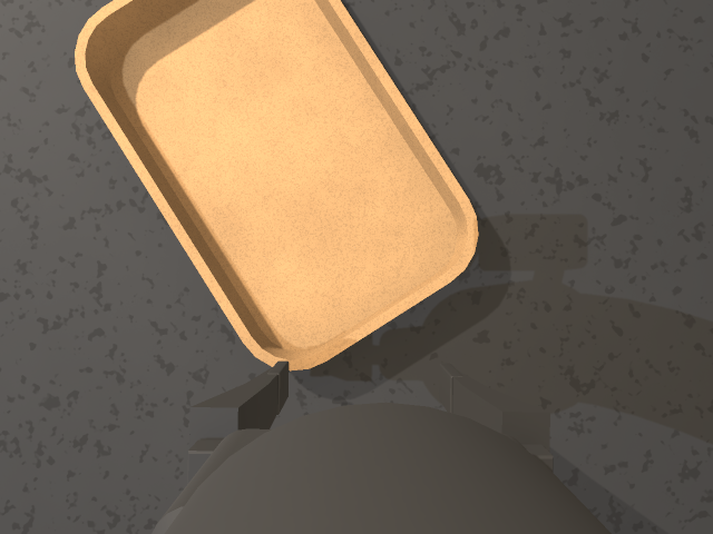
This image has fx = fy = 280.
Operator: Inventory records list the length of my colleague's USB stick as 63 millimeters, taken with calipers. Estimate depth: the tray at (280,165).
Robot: The depth of the tray at (280,165) is 168 millimeters.
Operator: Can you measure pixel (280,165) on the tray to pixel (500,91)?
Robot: Between pixel (280,165) on the tray and pixel (500,91), the distance is 139 millimeters.
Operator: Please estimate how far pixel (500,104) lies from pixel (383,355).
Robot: The direct distance between pixel (500,104) and pixel (383,355) works out to 166 millimeters.
